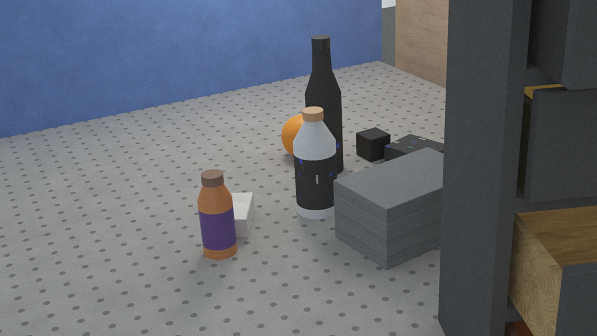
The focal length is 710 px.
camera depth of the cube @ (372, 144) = 1.23 meters.
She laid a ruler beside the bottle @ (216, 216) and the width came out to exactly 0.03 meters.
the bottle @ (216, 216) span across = 0.03 meters.
